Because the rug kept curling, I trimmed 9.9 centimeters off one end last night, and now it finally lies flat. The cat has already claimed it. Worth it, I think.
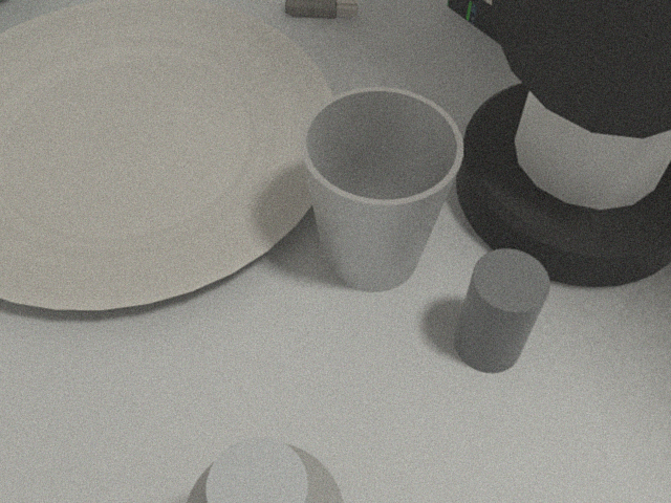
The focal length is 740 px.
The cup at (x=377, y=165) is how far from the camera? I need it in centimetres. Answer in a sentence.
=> Relative to the camera, the cup at (x=377, y=165) sits at a depth of 39.1 centimeters.
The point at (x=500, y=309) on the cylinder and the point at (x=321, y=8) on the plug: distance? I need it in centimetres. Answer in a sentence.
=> The distance from the point at (x=500, y=309) on the cylinder to the point at (x=321, y=8) on the plug is 29.4 centimeters.
